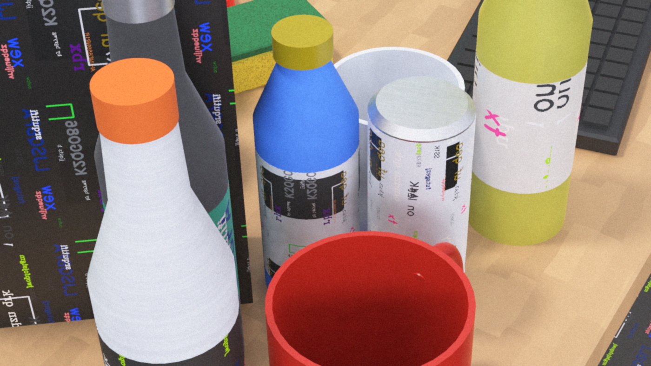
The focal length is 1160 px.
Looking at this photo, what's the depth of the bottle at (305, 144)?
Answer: Estimated at 573 mm.
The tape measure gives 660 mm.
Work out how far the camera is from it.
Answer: The depth is 660 mm.
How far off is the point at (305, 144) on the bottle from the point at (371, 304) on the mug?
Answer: Straight line: 98 mm.
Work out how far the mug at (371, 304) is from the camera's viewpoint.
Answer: 638 mm from the camera.
